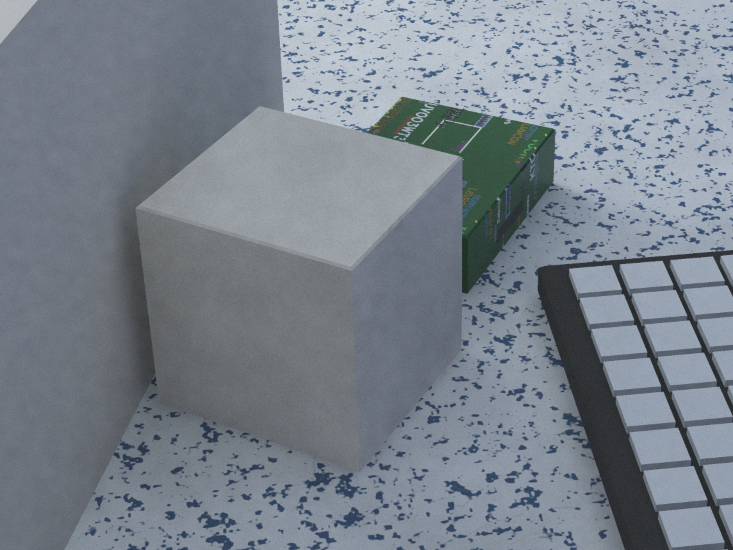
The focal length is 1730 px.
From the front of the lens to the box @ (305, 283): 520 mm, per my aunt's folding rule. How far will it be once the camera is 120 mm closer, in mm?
400
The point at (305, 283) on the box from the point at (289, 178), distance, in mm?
46
